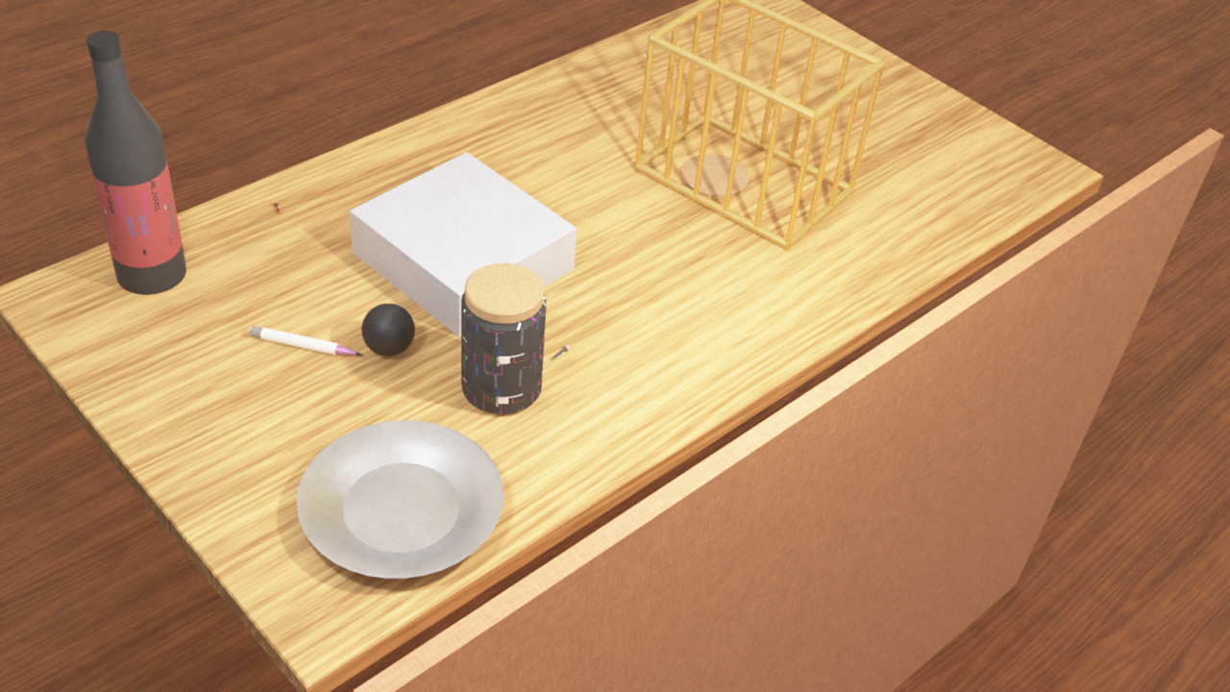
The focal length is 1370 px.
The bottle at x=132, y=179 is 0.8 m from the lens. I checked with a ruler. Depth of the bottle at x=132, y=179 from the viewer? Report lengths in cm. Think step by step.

Distance ≈ 80.0 cm (your figure)
Answer: 80.0 cm
